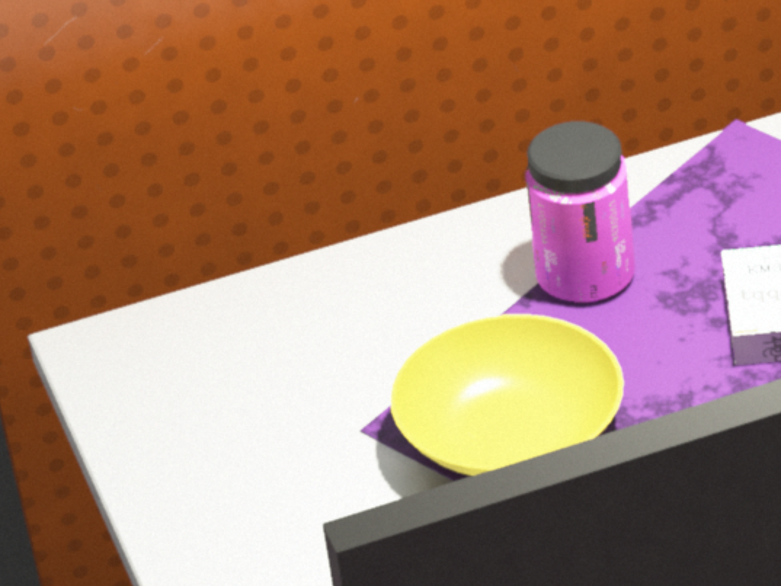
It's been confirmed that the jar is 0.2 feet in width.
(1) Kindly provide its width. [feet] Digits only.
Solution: 0.2
